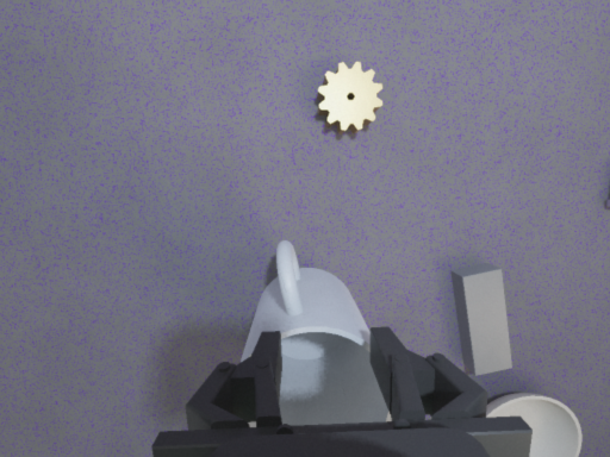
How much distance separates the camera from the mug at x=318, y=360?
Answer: 0.261 m
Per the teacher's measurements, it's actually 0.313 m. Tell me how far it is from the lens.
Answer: 0.313 m
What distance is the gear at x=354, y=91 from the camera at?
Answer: 0.259 m
